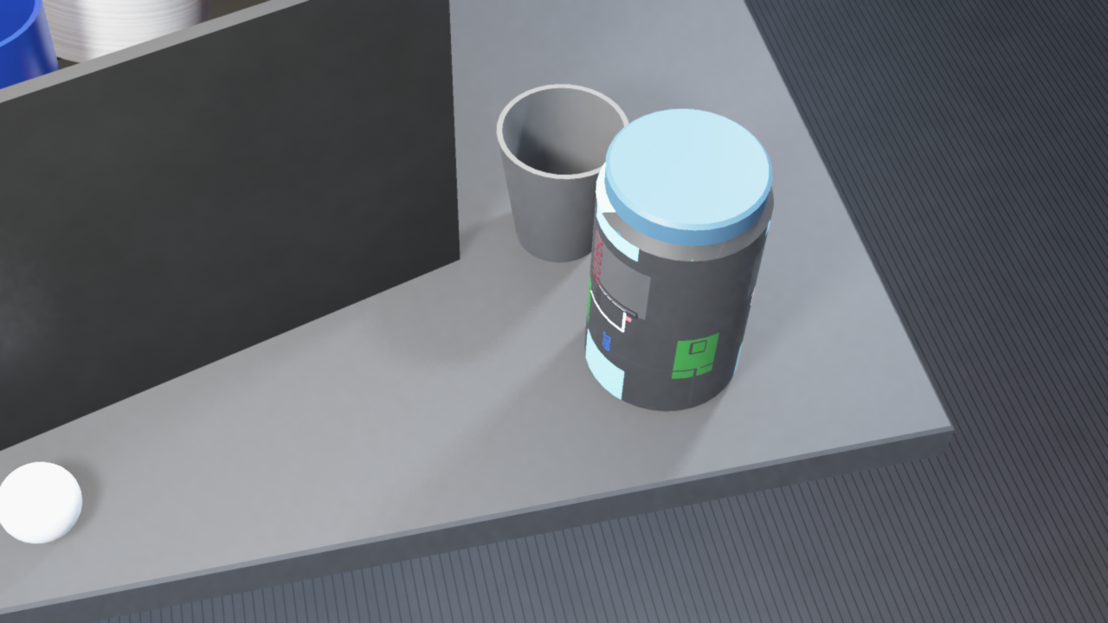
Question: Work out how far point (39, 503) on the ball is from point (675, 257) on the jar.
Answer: Approximately 0.327 metres

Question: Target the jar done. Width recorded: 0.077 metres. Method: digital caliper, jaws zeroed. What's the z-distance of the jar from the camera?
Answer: Approximately 0.587 metres

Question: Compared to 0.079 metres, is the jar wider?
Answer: No

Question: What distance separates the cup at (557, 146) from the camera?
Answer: Approximately 0.744 metres

